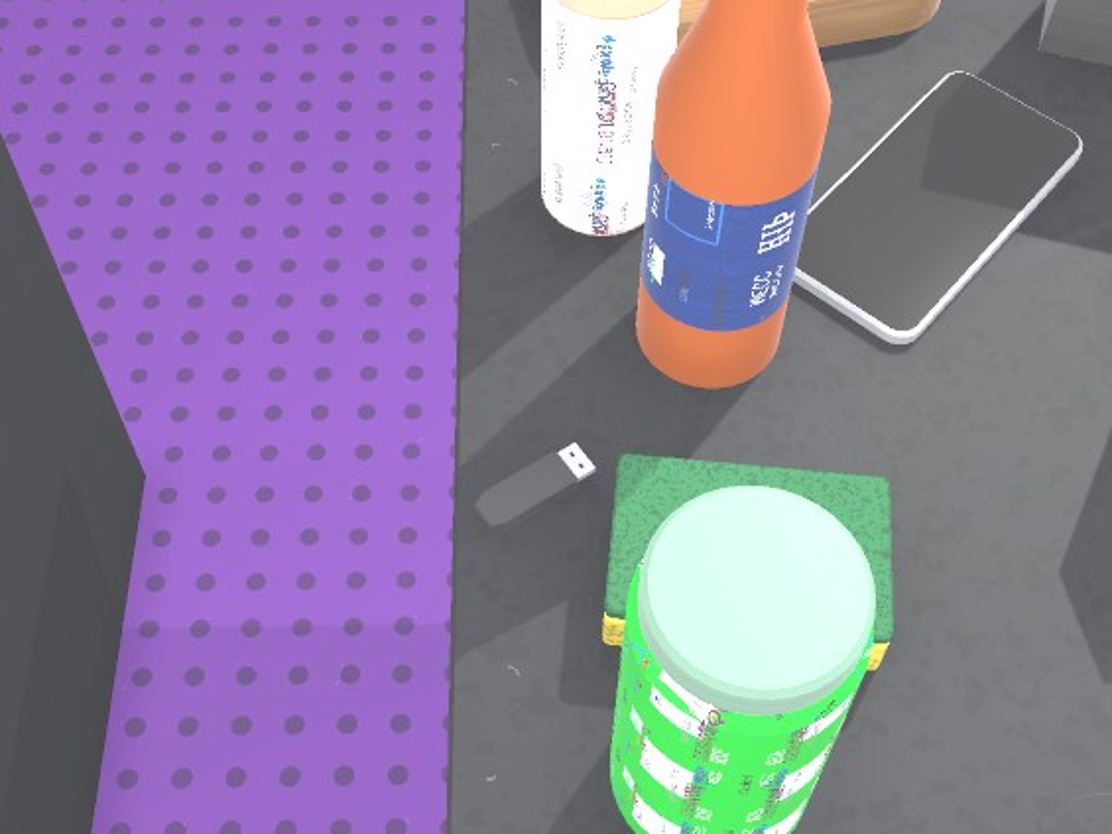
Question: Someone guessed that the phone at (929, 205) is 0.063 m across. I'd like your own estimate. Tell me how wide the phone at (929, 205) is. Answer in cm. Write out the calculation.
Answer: Distance ≈ 67.2 cm
Edge pixels: (871, 150), (989, 257)
Apparent span = √((989 - 871)² + (257 - 150)²) = 159 px
Focal length ≈ 1540 px
Actual span = distance × apparent span / focal length = 67.2 × 159 / 1540 = 6.9 cm
